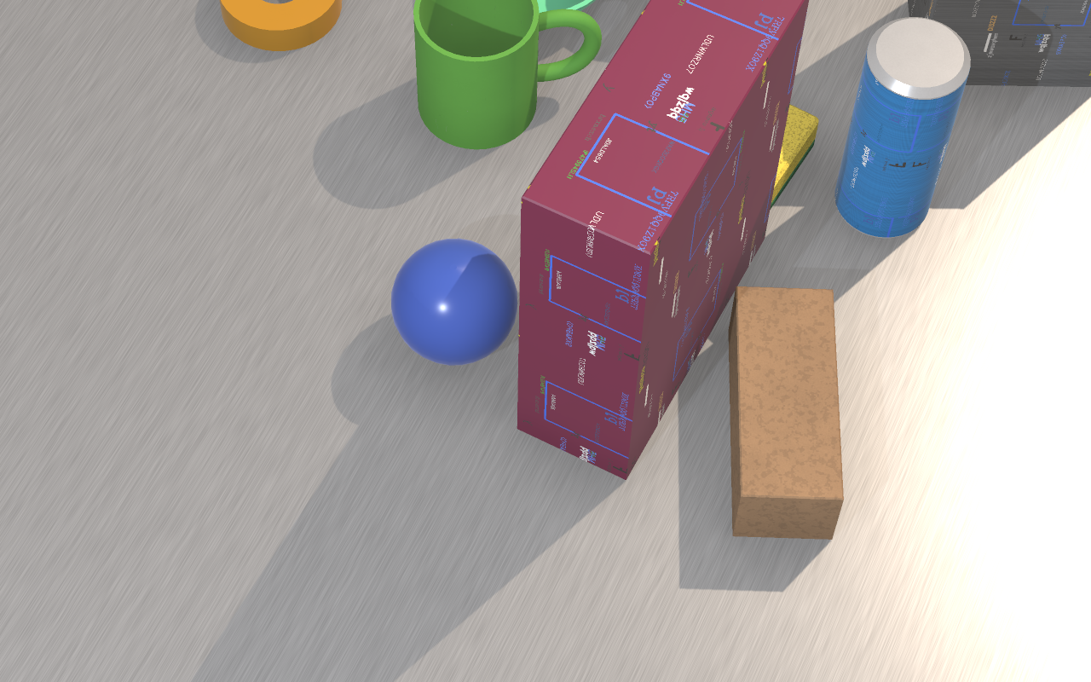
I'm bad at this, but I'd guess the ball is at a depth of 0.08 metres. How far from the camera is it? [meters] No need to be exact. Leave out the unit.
1.13
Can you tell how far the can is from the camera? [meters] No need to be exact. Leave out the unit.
1.13
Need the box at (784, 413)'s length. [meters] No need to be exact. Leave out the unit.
0.13
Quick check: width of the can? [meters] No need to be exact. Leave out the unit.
0.05
